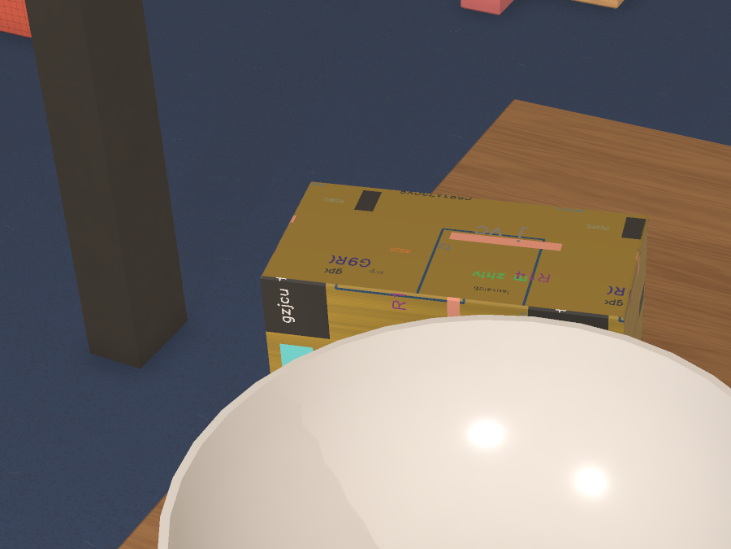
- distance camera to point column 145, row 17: 273.8 centimeters.
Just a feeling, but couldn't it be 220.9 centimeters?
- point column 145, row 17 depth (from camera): 273.8 centimeters.
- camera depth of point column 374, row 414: 60.3 centimeters.
